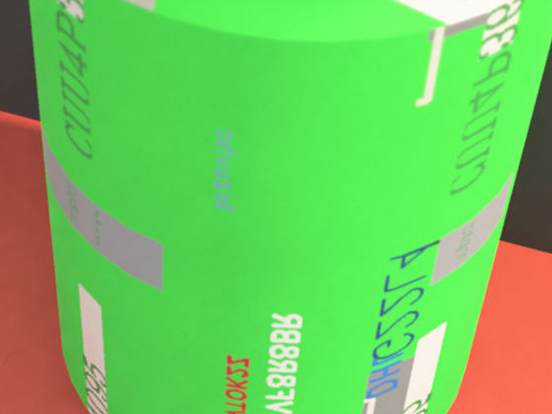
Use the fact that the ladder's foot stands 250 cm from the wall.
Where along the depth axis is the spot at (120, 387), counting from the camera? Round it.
22 cm.
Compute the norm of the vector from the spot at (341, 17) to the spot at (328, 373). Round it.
7 cm.
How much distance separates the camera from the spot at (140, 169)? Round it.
18 cm.
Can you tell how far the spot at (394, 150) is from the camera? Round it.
17 cm.
